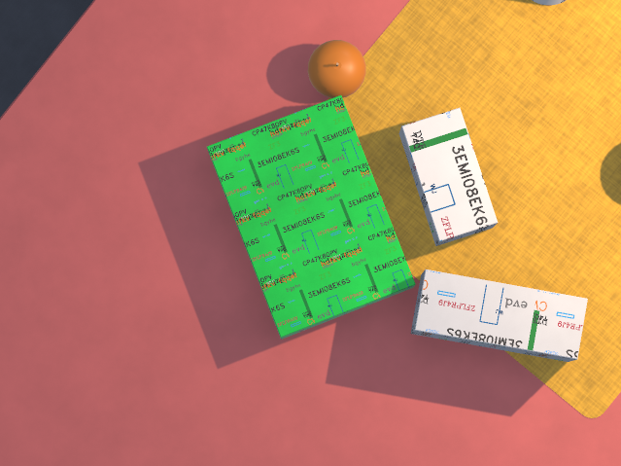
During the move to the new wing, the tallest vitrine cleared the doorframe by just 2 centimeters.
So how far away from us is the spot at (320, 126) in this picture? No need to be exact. 258 centimeters.
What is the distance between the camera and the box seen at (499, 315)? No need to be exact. 253 centimeters.
